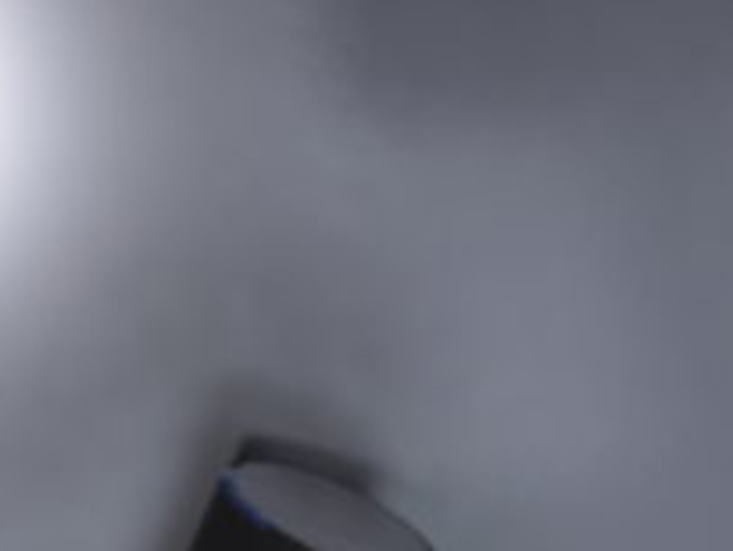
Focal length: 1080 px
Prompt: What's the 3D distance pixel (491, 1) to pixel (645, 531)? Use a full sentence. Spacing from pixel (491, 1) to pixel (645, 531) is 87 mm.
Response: The 3D distance between pixel (491, 1) and pixel (645, 531) comes to 87 mm.

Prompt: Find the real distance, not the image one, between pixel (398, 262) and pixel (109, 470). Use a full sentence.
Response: Pixel (398, 262) and pixel (109, 470) are 53 mm apart.

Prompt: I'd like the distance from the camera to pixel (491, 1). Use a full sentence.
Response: Measured from the camera, pixel (491, 1) is 154 mm away.

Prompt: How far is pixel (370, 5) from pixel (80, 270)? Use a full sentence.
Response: The segment joining pixel (370, 5) and pixel (80, 270) has a length of 54 mm.

